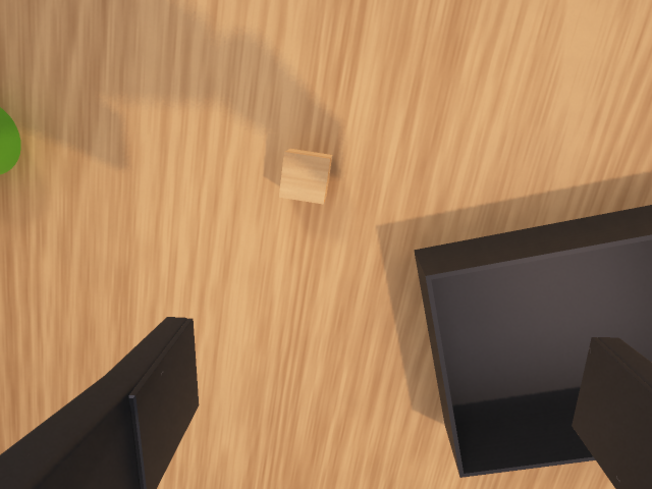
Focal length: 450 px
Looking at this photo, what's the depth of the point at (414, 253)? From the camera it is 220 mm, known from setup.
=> The point at (414, 253) has a depth from the camera of 220 mm.
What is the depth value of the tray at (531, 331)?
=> The distance between the lens and the tray at (531, 331) is 224 mm.
